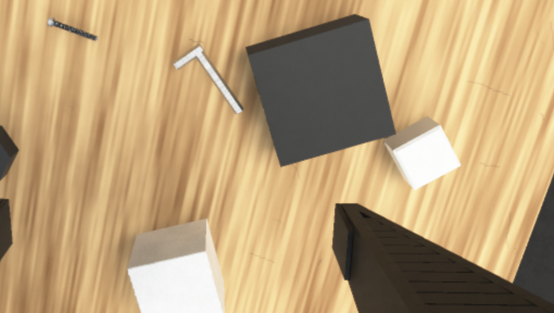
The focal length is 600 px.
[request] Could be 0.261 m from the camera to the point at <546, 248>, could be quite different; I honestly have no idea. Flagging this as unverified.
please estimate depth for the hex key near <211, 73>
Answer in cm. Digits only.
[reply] 28.8
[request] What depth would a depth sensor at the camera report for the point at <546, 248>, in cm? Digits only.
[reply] 113.6
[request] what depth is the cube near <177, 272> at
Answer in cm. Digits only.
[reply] 28.2
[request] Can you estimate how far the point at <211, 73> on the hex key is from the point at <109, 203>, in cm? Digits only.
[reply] 8.8
